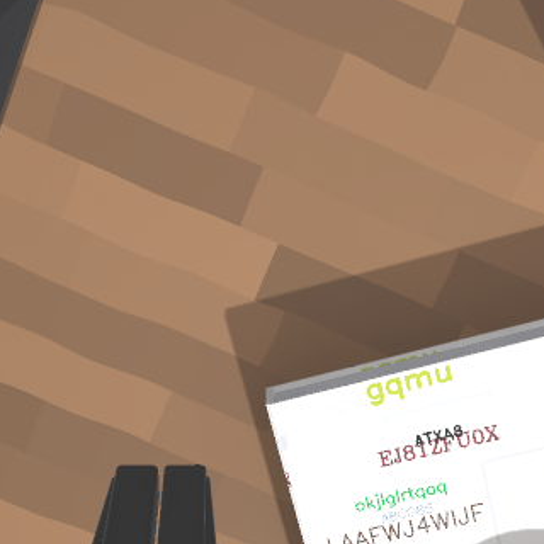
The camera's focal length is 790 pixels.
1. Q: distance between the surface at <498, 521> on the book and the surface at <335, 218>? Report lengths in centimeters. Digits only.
10.4
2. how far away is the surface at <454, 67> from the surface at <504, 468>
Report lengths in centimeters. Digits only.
11.8
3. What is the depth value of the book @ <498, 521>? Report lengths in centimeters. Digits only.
23.8
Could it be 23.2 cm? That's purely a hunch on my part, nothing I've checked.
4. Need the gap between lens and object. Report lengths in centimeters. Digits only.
23.8
